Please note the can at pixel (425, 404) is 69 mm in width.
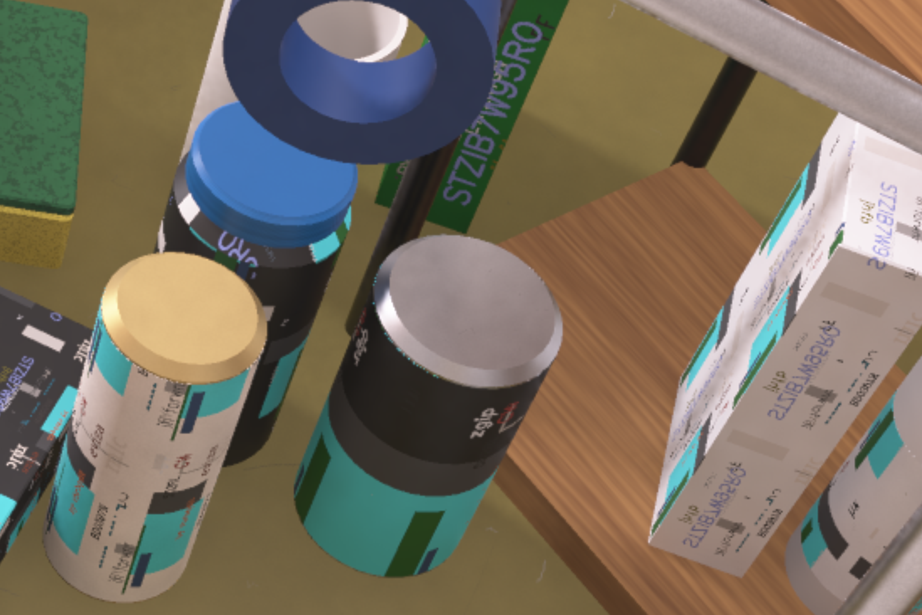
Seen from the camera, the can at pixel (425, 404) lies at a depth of 818 mm.
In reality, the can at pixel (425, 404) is 69 mm wide.
